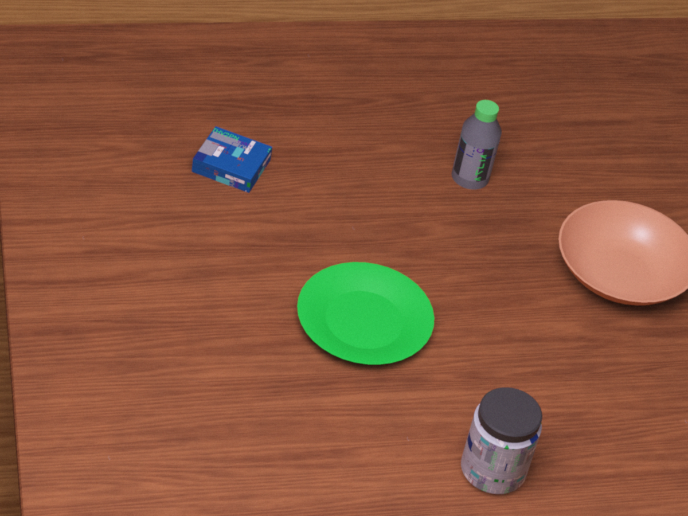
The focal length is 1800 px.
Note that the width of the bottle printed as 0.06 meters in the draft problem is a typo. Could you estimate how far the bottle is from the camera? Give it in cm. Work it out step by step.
Physical size ≈ 5.2 cm
Edges: (459, 139), (497, 149)
Apparent size = sqrt((497 - 459)^2 + (149 - 139)^2) = 39 px
Depth = focal length * physical size / apparent size = 1800 * 5.2 / 39 = 240.0 cm
